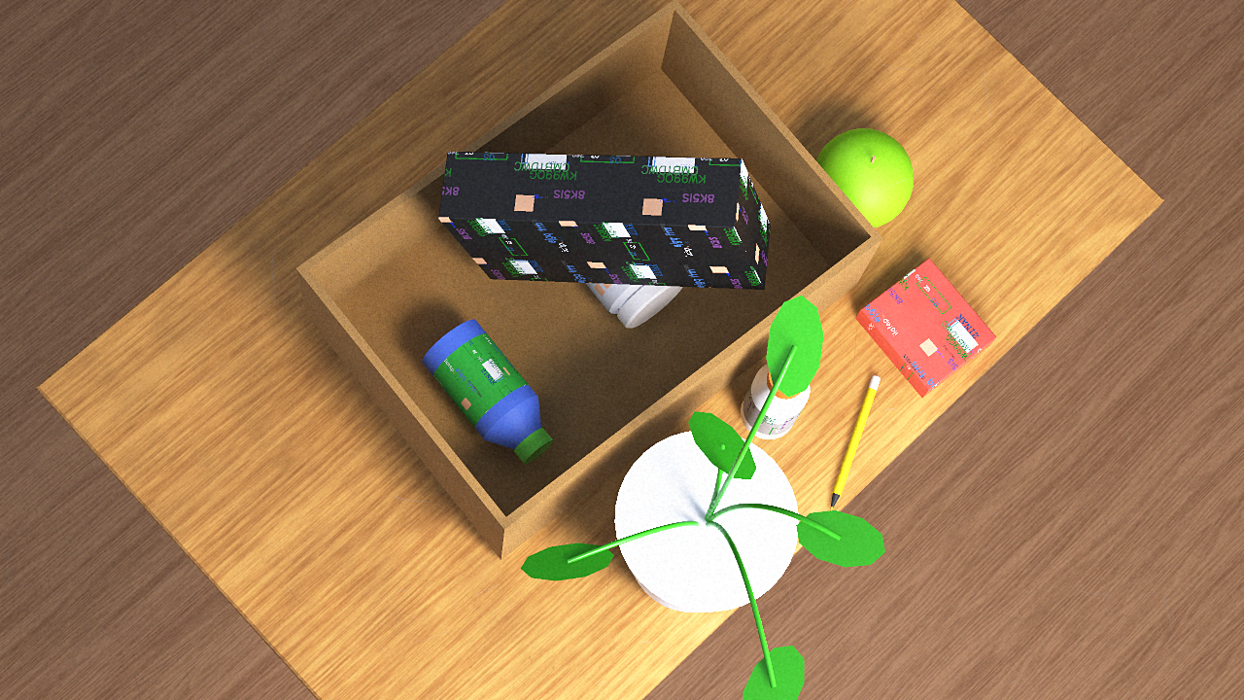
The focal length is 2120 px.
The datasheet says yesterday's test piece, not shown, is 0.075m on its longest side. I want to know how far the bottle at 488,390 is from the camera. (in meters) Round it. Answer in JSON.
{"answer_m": 1.7}
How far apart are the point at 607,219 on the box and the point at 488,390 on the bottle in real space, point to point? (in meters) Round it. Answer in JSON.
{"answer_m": 0.2}
